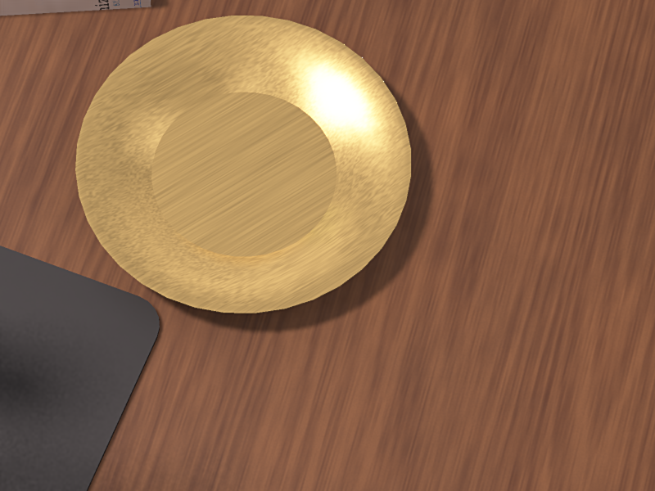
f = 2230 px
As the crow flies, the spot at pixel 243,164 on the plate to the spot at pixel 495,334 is 13.2 centimeters.
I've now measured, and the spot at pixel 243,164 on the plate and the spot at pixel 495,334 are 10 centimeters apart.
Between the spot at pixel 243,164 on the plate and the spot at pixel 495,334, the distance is 10 centimeters.
